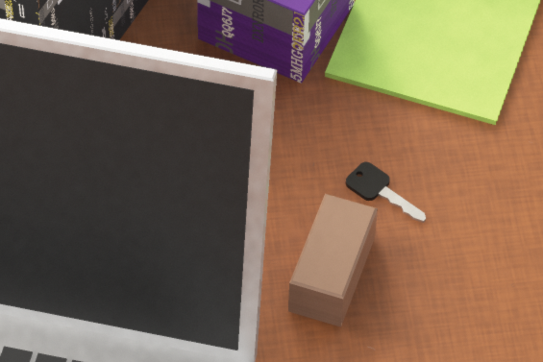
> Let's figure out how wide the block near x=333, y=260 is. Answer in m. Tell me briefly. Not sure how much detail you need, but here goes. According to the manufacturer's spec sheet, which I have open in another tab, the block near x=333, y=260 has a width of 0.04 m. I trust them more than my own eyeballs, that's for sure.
The span of the block near x=333, y=260 from edge to edge is 0.04 m.
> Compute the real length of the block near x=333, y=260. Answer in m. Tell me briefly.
The span of the block near x=333, y=260 along its longest direction is 0.08 m.
